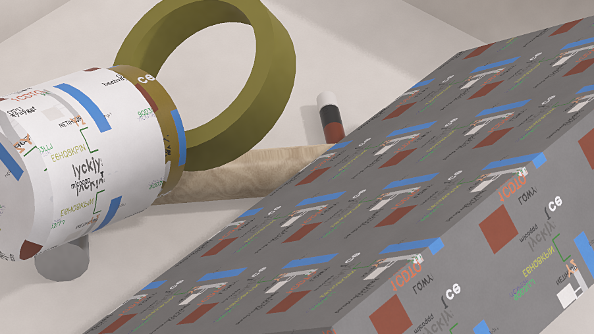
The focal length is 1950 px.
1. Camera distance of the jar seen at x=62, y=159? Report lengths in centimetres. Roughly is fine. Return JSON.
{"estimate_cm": 89}
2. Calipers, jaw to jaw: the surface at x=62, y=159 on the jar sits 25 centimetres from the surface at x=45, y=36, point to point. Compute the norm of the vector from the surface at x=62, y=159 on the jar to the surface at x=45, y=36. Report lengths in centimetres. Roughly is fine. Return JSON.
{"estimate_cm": 25}
